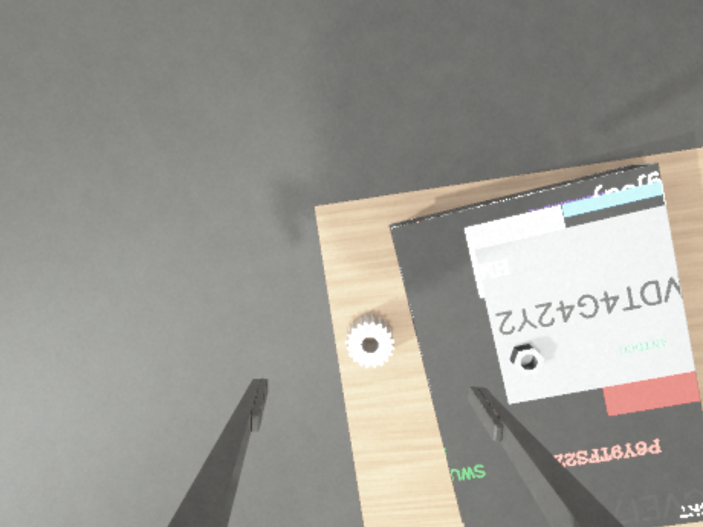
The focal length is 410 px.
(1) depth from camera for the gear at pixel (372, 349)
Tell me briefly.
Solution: That's 0.238 m.
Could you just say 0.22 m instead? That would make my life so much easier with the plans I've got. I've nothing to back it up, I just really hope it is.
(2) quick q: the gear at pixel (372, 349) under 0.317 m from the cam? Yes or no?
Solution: yes
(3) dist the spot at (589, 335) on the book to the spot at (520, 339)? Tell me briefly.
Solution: It comes to 0.033 m.
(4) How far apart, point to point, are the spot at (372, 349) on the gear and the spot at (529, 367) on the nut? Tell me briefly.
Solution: Roughly 0.08 m in a straight line.
